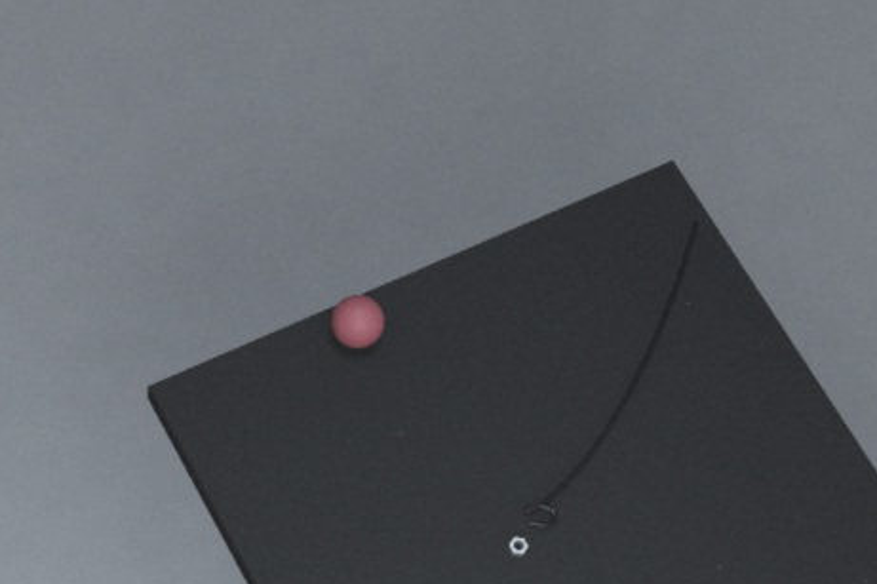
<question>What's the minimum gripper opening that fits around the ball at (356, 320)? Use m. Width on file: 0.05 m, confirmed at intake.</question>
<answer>0.05 m</answer>
